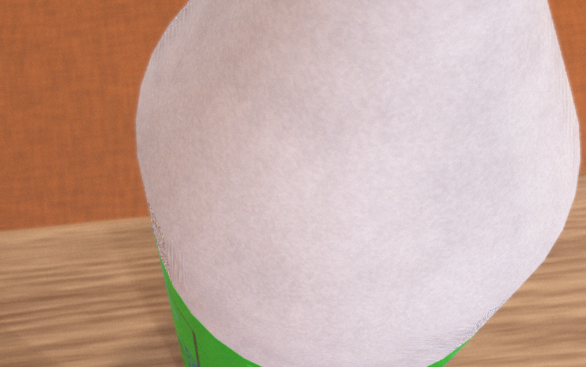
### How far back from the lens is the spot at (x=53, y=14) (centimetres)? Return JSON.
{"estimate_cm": 139}

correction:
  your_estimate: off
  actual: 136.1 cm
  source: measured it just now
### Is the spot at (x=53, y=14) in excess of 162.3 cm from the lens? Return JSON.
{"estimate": false}

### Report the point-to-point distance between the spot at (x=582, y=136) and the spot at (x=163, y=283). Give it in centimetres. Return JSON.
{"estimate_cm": 108.5}

